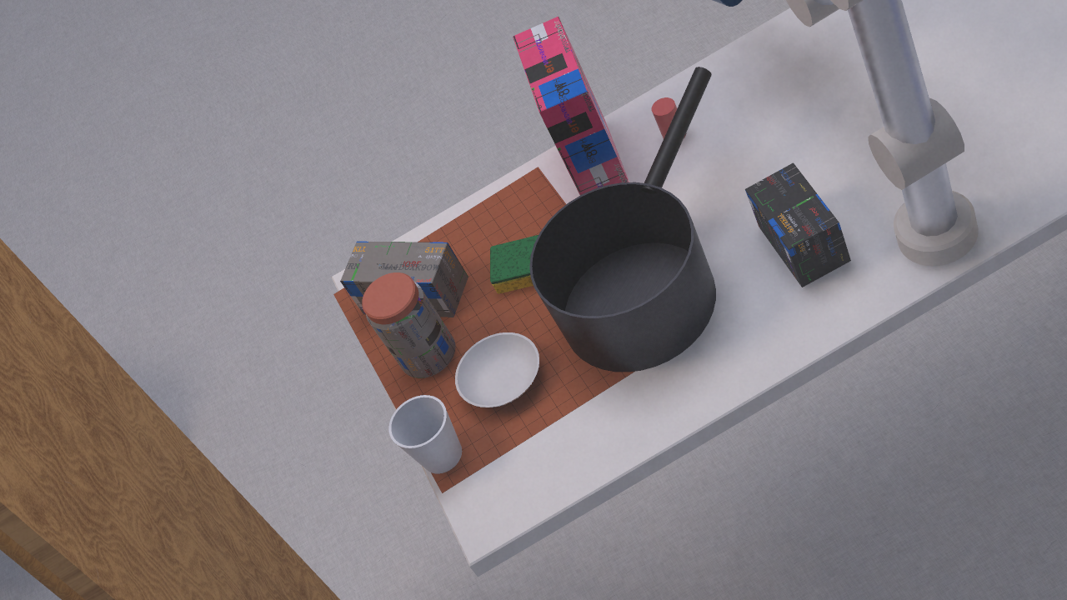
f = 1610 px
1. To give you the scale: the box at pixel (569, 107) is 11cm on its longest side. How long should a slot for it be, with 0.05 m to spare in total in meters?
0.16 m
